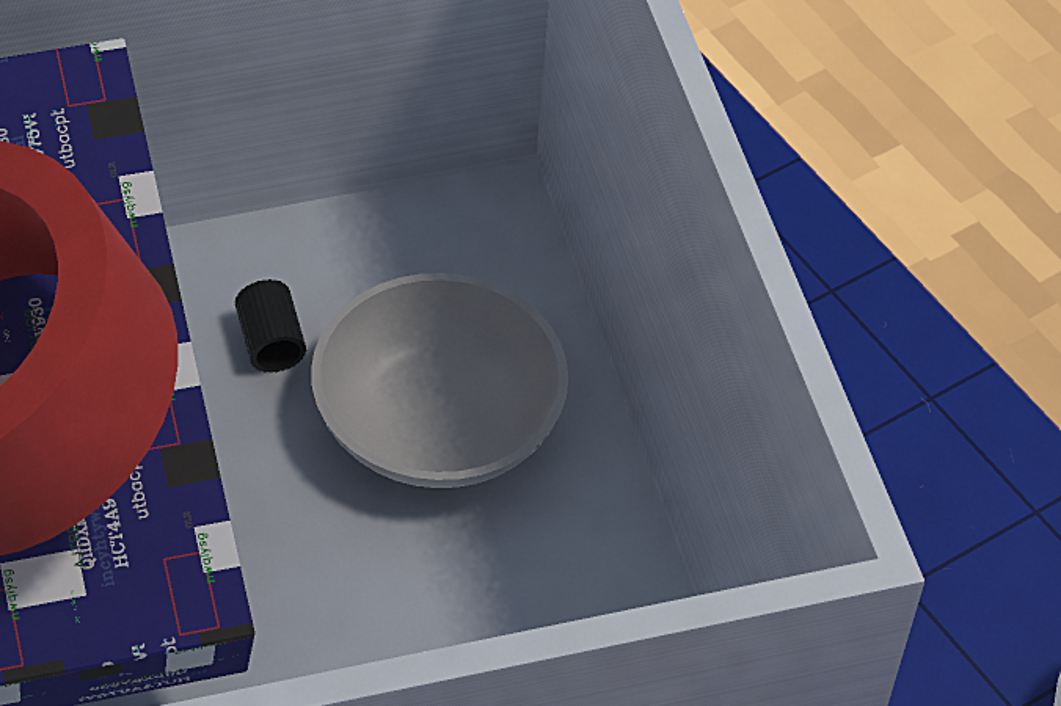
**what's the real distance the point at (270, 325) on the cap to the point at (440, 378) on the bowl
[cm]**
~5.9 cm

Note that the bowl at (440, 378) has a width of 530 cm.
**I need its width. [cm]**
It looks closer to 8.2 cm, so I'd double-check that 530 cm.

